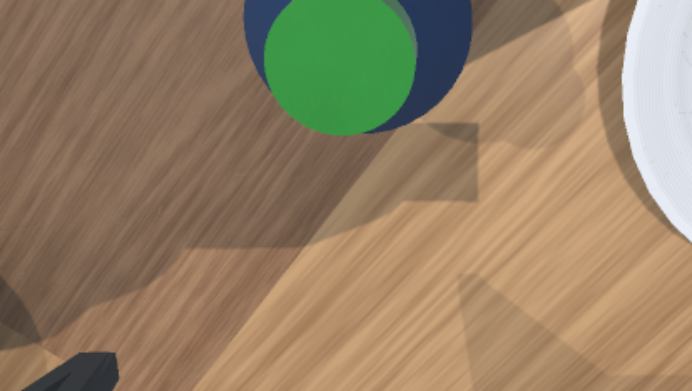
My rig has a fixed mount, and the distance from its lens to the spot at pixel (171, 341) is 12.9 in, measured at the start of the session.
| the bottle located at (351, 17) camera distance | 6.2 in |
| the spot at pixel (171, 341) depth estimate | 12.9 in |
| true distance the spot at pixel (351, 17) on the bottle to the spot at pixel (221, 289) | 7.1 in |
